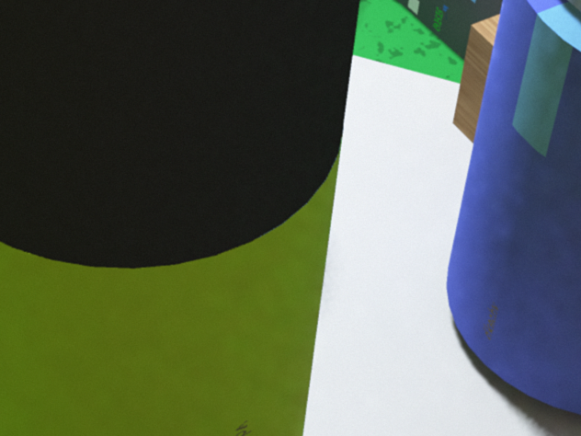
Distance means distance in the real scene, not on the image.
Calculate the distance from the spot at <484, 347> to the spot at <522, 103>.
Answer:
Just about 88 mm.
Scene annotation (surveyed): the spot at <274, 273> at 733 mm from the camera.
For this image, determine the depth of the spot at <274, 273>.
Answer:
That's given as 733 mm.
